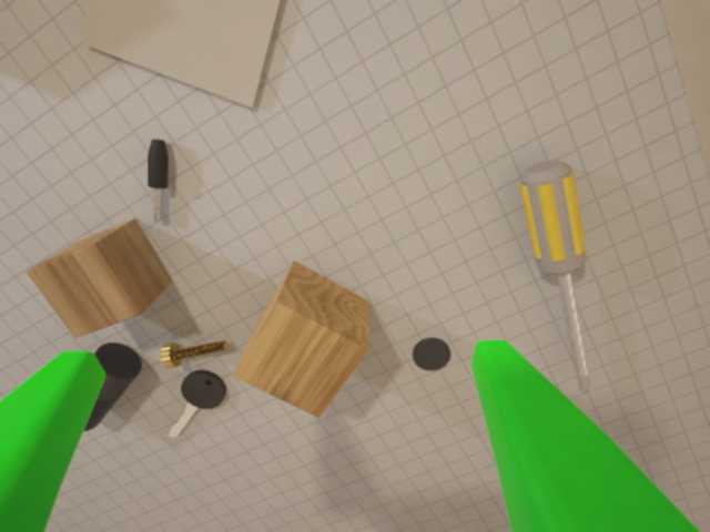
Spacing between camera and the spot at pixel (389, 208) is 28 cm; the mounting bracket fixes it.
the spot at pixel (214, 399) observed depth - 33.8 cm
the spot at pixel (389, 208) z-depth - 28 cm
